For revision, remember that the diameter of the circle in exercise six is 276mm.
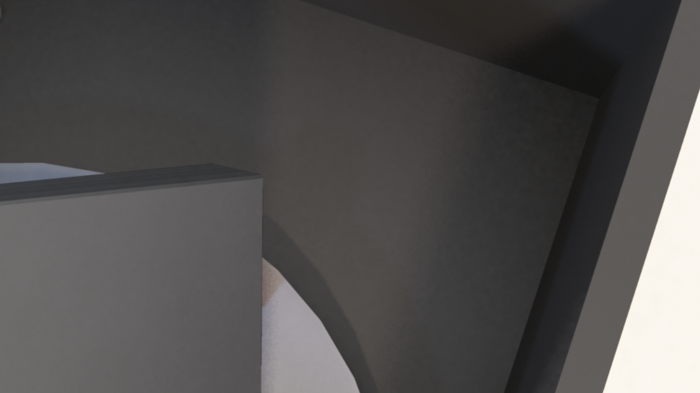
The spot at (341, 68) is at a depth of 750mm.
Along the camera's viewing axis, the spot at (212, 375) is 560mm out.
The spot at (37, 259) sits 523mm from the camera.
